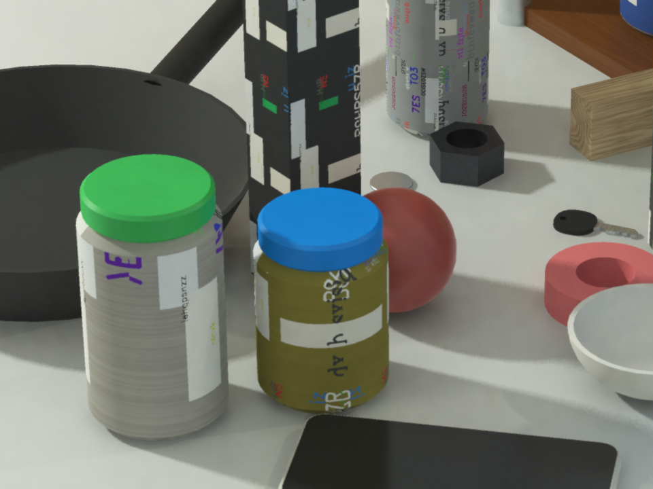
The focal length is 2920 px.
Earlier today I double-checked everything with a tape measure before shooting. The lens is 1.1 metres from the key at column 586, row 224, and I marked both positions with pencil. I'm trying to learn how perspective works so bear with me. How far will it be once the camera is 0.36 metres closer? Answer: That would be 0.74 metres.
